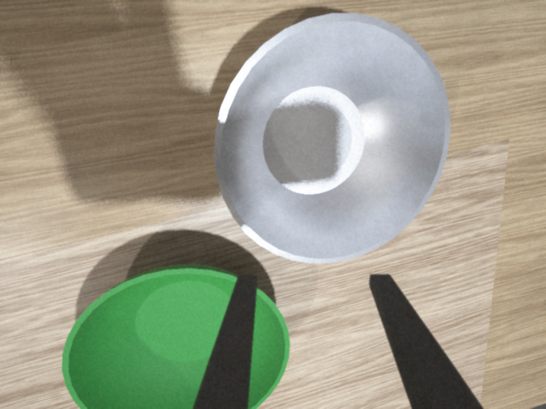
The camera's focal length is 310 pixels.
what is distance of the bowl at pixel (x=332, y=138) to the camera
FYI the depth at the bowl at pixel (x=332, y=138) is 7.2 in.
7.2 in
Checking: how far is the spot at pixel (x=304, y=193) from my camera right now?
roughly 7.5 in
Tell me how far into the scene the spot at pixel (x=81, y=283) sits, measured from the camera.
roughly 7.3 in
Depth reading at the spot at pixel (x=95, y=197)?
roughly 6.8 in
